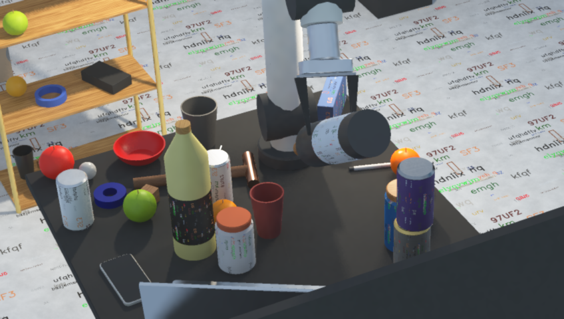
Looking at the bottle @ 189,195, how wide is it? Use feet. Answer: Around 0.3 ft.
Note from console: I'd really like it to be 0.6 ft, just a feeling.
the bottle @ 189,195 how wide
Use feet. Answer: Around 0.3 ft.
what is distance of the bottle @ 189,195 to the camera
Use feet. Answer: Around 8.5 ft.
